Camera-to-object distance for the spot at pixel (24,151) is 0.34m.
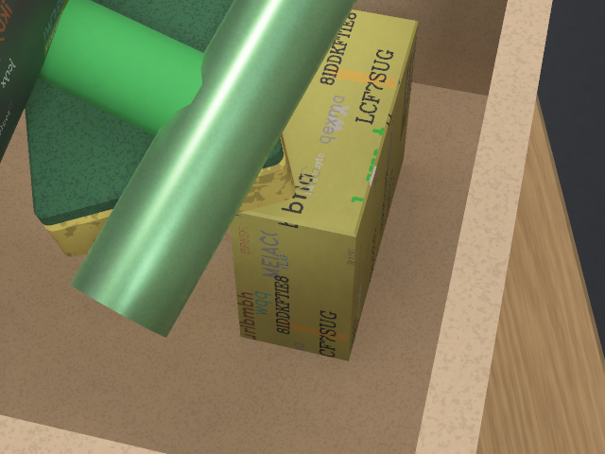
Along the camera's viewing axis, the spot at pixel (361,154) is 0.264m out.
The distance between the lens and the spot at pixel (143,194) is 0.217m.
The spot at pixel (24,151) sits 0.34m from the camera.
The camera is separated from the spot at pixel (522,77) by 0.168m.
